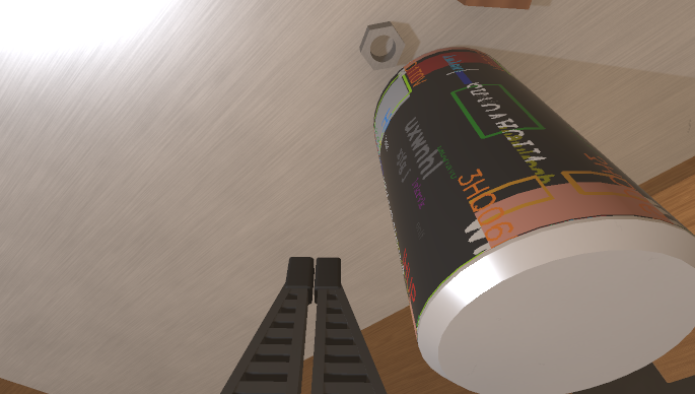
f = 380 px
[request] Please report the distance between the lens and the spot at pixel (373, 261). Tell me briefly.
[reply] Relative to the camera, the spot at pixel (373, 261) sits at a depth of 24.3 cm.
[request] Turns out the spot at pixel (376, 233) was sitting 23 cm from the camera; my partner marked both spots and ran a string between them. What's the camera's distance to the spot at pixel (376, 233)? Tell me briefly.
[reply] The z-distance from the camera to the spot at pixel (376, 233) is 23 cm.
